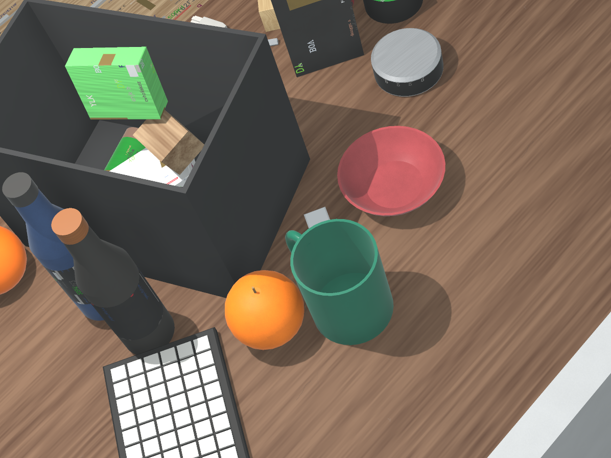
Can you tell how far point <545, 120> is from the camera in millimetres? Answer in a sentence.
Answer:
The range from the camera to point <545, 120> is 1210 mm.
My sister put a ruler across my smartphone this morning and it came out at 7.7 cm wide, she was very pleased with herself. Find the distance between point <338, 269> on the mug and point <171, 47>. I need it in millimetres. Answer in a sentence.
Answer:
Measured in 3D, the distance from point <338, 269> on the mug to point <171, 47> is 303 mm.
